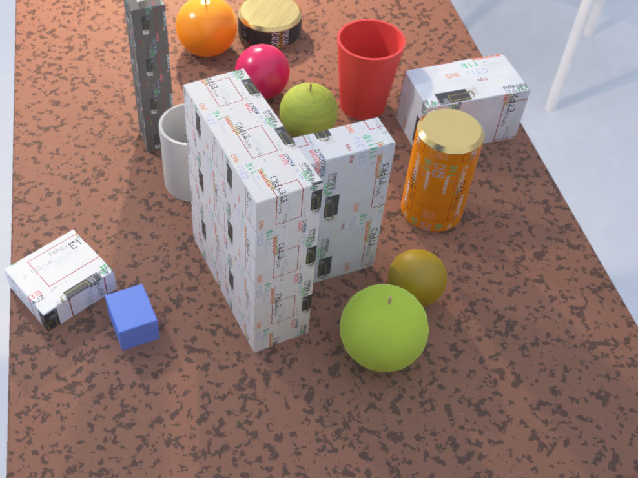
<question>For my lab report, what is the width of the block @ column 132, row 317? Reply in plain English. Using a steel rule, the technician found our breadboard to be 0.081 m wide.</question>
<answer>Approximately 0.039 m.</answer>
